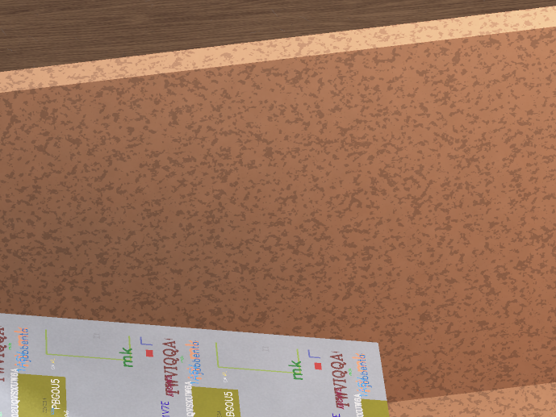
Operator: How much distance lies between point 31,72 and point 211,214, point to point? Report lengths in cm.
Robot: 8.4 centimetres.
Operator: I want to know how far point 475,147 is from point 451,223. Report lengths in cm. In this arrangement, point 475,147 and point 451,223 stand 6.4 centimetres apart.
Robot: 6.4 centimetres.
